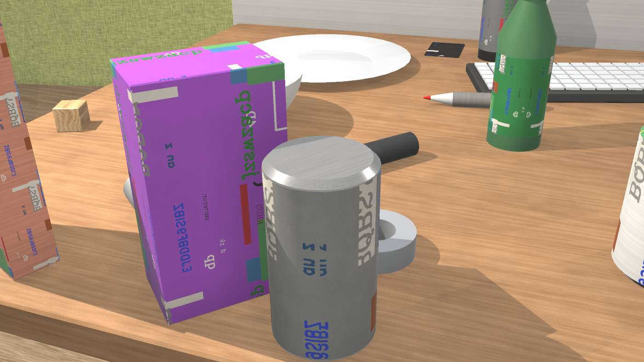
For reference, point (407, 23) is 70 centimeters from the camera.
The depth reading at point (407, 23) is 70 centimeters.
